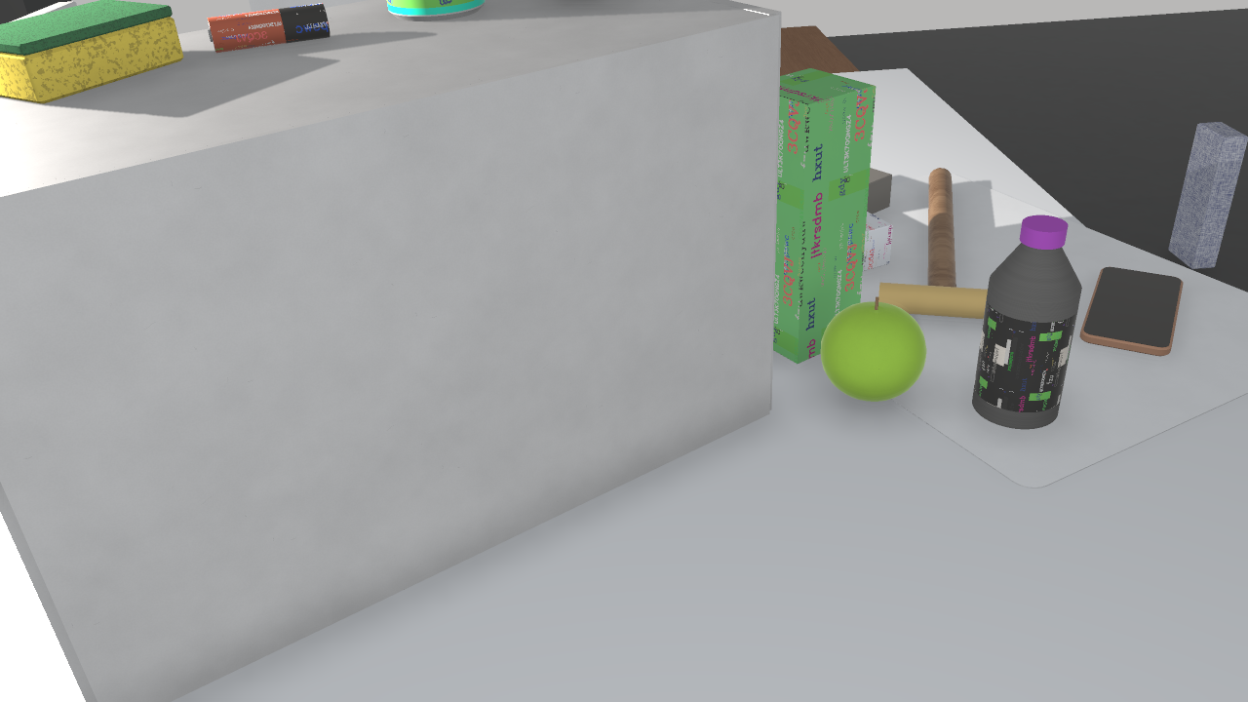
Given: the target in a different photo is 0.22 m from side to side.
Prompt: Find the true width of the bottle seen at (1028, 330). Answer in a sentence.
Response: The true width of the bottle seen at (1028, 330) is 0.062 m.

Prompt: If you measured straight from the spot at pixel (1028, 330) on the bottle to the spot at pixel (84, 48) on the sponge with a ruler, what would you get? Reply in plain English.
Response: Straight-line distance, the spot at pixel (1028, 330) on the bottle to the spot at pixel (84, 48) on the sponge: 0.623 m.

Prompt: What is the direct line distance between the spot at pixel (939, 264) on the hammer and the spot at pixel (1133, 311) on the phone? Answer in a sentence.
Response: A string stretched from the spot at pixel (939, 264) on the hammer to the spot at pixel (1133, 311) on the phone would measure 0.168 m.

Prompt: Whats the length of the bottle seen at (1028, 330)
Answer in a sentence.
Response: The longest visible dimension of the bottle seen at (1028, 330) is 0.159 m.

